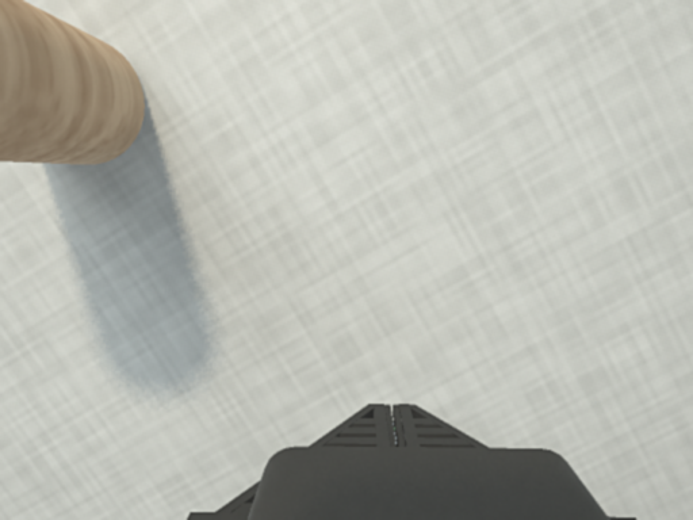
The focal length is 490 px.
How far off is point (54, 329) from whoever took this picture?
approx. 164 mm
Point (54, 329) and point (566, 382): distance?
approx. 172 mm
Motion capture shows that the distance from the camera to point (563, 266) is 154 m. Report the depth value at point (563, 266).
I think there's been a mix-up: it looks like 154 mm, not 154 m.
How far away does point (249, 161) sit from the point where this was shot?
approx. 152 mm
